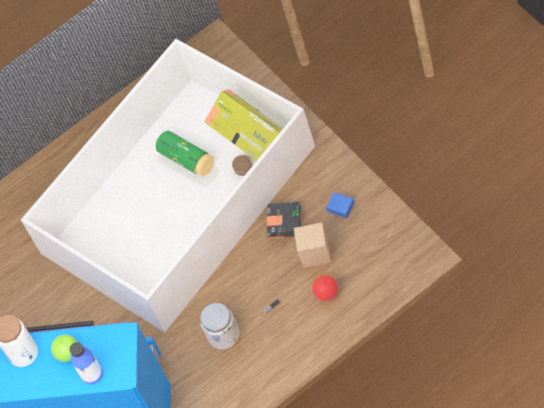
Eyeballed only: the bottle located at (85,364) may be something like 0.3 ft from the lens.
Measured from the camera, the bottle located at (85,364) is 13.8 ft away.
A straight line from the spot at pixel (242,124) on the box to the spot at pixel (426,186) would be 3.4 ft long.
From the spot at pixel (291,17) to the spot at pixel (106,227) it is 3.7 ft.
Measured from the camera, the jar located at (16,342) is 13.9 ft away.
